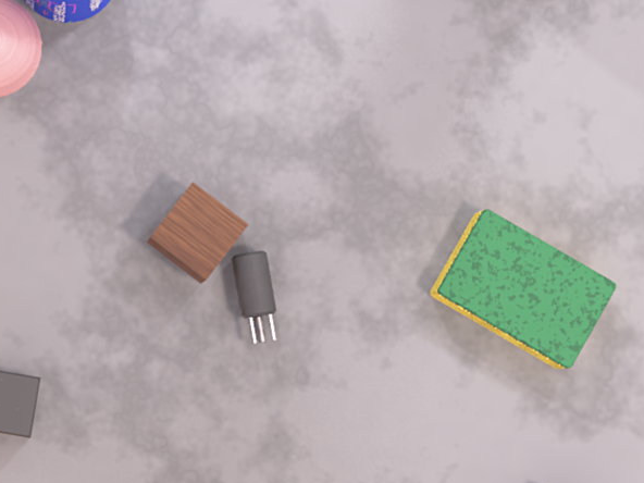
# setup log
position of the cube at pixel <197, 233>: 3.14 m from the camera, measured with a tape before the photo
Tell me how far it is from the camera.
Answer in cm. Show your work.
Depth = 314.0 cm (given)
There's nothing to calculate: the depth is 314.0 cm.
